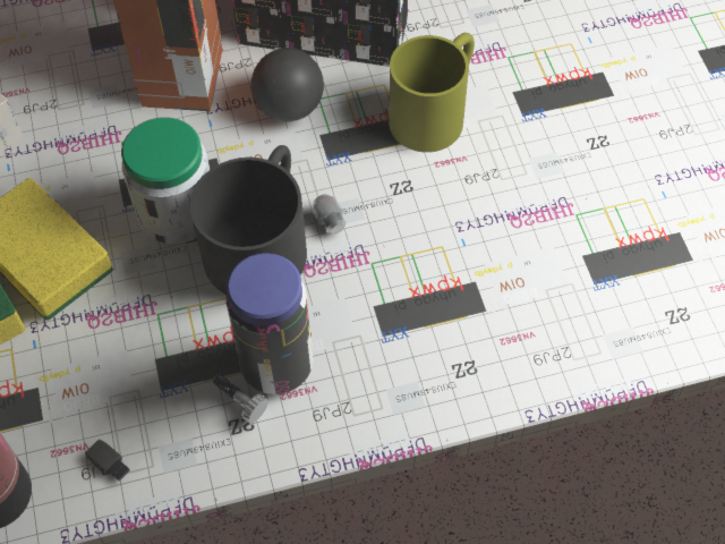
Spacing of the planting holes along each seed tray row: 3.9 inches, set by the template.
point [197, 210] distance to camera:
39.3 inches
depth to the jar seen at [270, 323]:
34.5 inches
